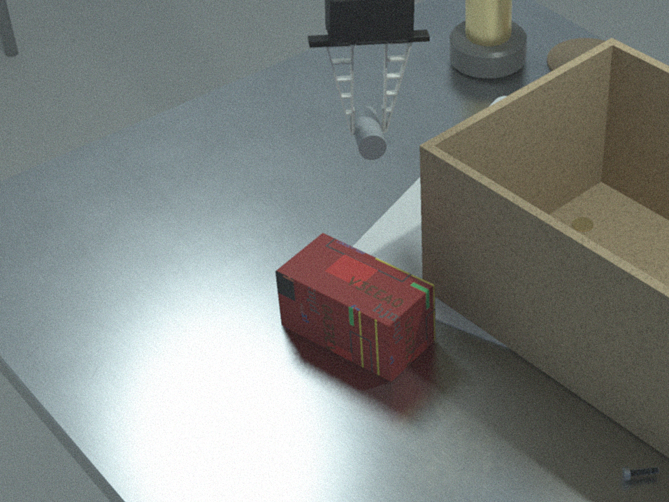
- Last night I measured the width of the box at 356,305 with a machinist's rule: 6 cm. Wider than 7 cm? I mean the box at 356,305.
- No.
